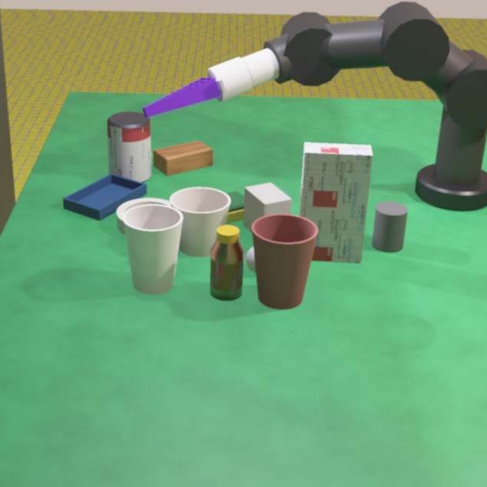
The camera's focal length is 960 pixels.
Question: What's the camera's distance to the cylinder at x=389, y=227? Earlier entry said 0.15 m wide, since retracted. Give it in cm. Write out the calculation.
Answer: Real span ≈ 4.7 cm
Edge pixels: (373, 225), (405, 228)
Span in pixels = sqrt((405 - 373)^2 + (228 - 225)^2) = 32 px
Distance = focal length * real span / span in pixels = 960 * 4.7 / 32 = 141.0 cm
